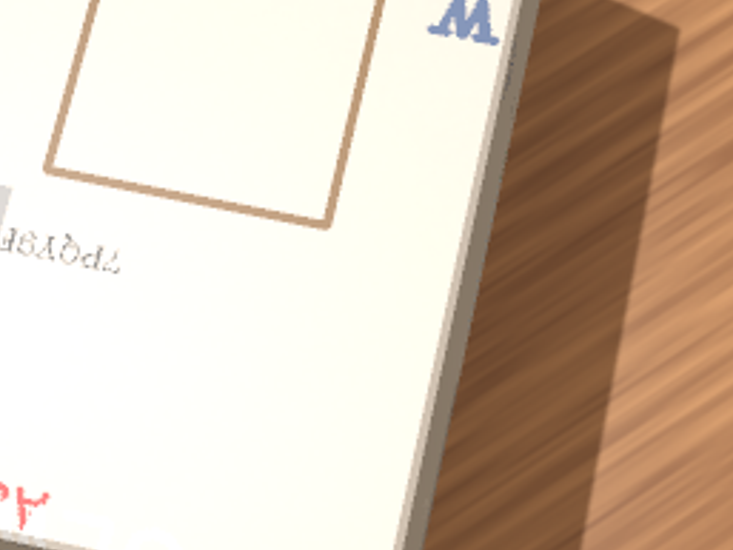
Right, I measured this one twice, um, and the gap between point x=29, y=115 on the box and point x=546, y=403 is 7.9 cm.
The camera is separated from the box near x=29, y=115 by 15.3 cm.
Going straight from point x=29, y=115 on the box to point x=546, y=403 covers 7.9 cm.
